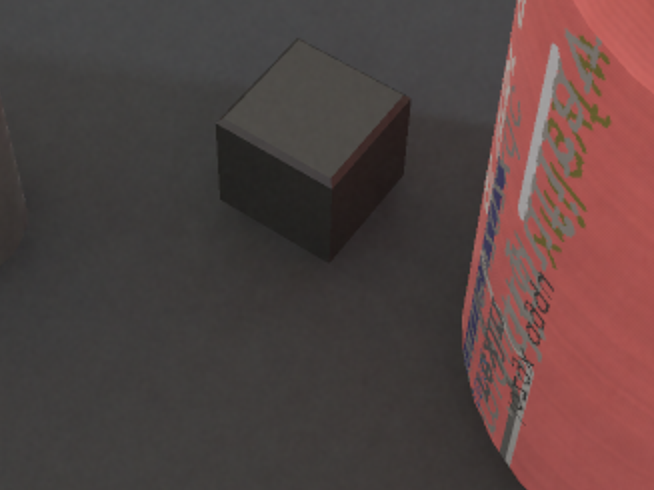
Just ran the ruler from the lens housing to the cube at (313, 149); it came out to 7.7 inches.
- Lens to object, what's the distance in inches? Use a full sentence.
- Along the camera's viewing axis, the cube at (313, 149) is 7.7 inches out.
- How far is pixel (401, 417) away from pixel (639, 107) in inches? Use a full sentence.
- The direct distance between pixel (401, 417) and pixel (639, 107) works out to 3.1 inches.
